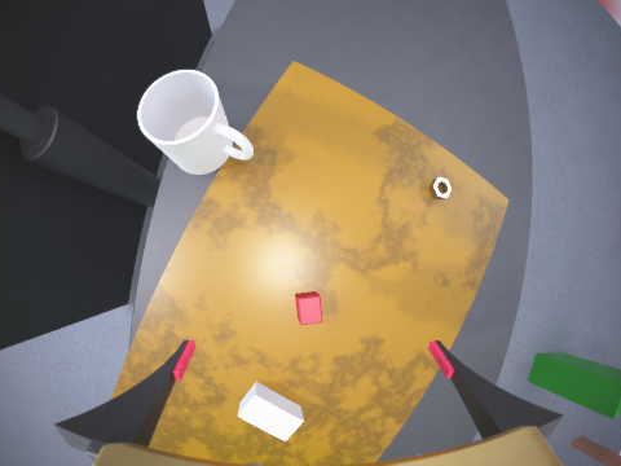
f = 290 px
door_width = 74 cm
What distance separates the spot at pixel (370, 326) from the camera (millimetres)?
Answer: approximately 339mm
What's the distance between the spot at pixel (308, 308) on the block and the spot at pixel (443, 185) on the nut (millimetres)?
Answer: approximately 237mm
